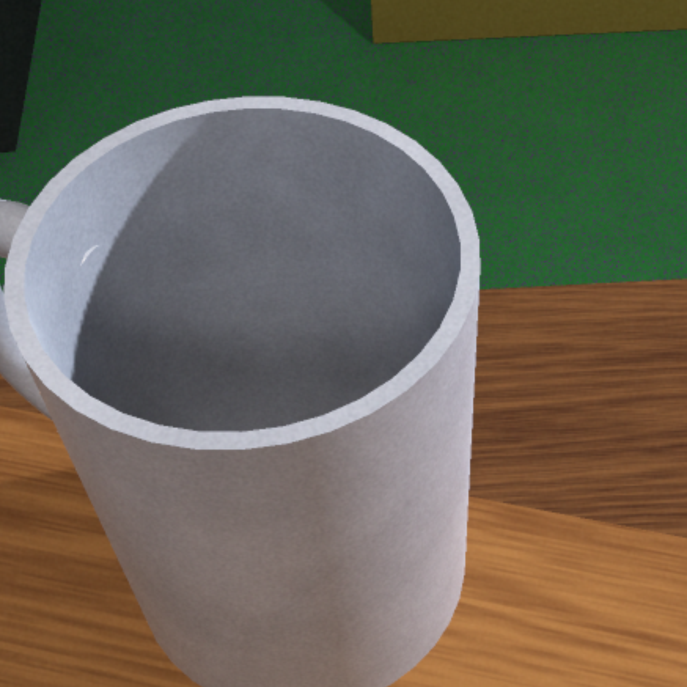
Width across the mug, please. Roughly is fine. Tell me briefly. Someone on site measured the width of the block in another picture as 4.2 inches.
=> My estimate is 3 inches.
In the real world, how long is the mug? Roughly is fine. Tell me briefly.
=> Estimated 5 inches.
